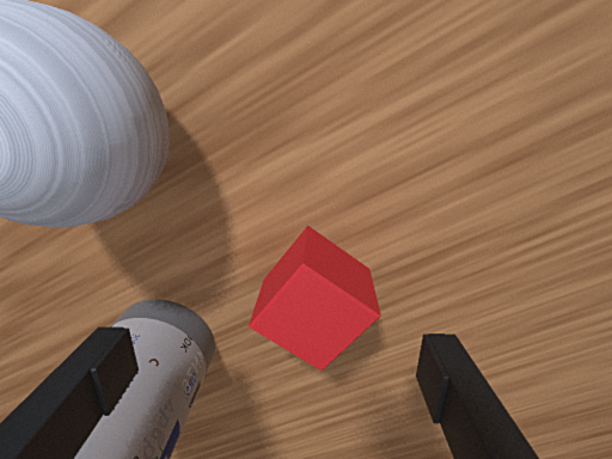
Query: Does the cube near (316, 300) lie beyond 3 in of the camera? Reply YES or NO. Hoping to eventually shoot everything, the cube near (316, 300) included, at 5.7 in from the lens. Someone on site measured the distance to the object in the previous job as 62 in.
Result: YES
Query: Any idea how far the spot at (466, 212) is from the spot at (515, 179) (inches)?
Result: 0.9
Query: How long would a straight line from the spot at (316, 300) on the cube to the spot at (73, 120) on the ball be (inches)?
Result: 3.5
